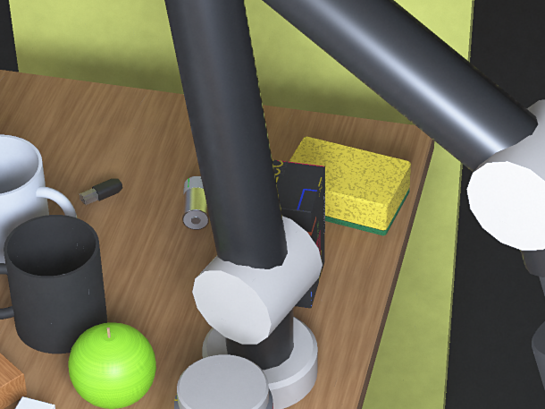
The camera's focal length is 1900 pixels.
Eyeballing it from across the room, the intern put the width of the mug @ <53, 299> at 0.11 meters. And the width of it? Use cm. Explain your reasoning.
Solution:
Distance from the camera ≈ 170.0 cm
Edges: (4, 243), (97, 324)
Apparent span = √((97 - 4)² + (324 - 243)²) = 123 px
Actual span = distance from the camera · apparent span / focal length = 170.0 · 123 / 1900 = 11.0 cm
